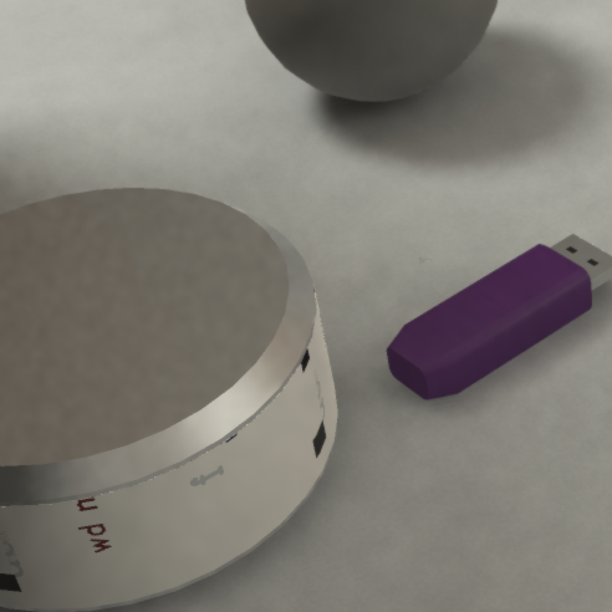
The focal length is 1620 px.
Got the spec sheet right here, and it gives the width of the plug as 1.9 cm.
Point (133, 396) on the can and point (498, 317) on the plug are 8.5 cm apart.
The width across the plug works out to 1.9 cm.
